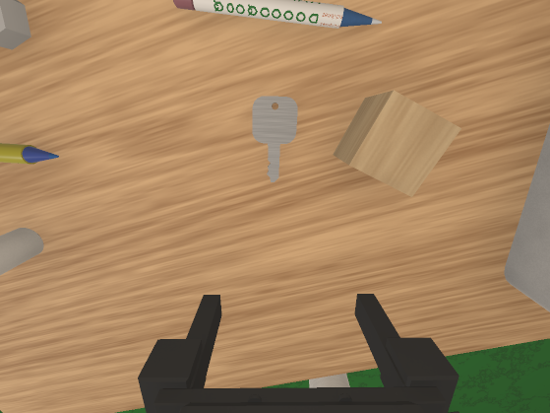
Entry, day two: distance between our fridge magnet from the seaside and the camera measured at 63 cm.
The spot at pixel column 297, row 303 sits 19 cm from the camera.
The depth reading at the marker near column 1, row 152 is 14 cm.
